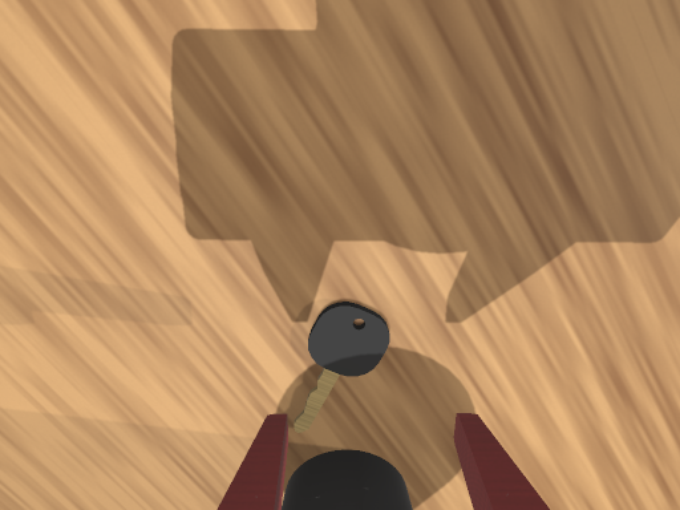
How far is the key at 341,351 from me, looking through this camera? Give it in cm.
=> 16.9 centimeters
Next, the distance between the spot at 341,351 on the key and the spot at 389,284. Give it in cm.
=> 2.7 centimeters
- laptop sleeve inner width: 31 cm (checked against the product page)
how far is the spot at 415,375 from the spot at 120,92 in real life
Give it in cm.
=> 12.6 centimeters
